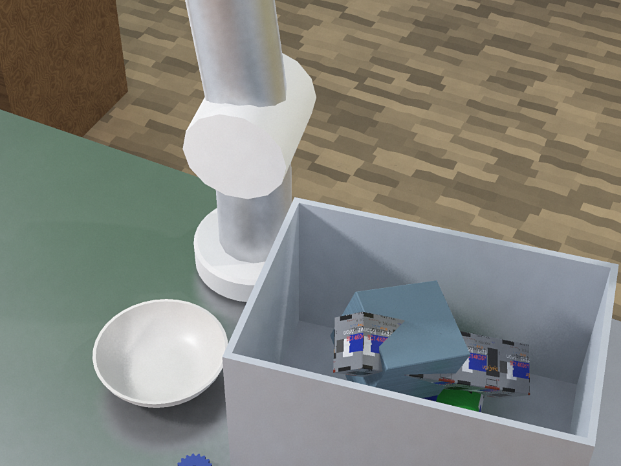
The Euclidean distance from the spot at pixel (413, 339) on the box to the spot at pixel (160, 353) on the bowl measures 0.303m.
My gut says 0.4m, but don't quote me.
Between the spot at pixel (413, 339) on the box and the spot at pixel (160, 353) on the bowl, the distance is 0.303m.
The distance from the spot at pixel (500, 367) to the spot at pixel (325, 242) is 0.202m.
